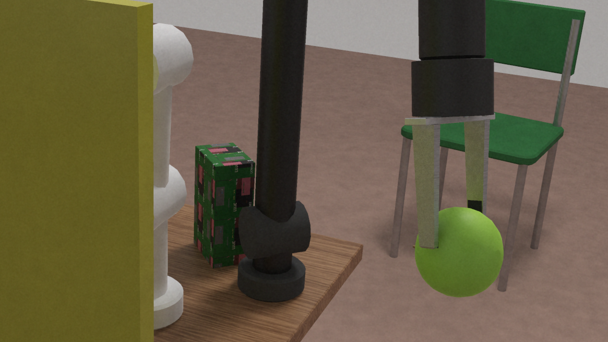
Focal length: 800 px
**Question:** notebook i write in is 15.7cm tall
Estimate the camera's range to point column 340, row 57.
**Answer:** 559.1cm

